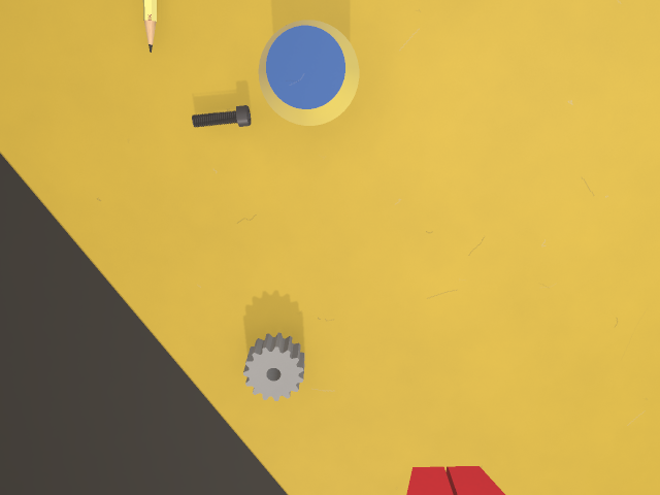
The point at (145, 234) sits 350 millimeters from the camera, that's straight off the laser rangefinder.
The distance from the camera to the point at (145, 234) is 350 millimeters.
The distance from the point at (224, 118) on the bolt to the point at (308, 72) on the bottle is 135 millimeters.
